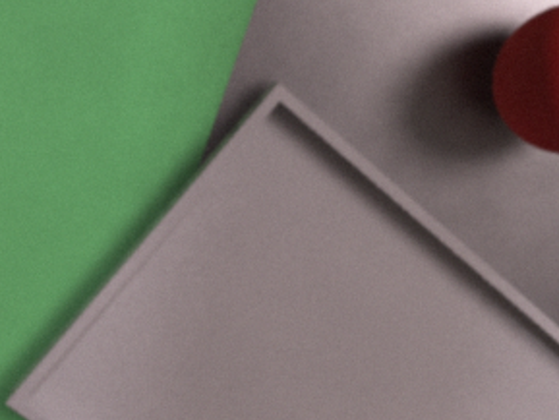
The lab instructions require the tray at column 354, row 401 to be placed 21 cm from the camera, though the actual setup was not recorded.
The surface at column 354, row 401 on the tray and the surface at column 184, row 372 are 5.8 cm apart.
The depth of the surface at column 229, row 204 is 23.8 cm.
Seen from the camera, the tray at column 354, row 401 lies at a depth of 26 cm.
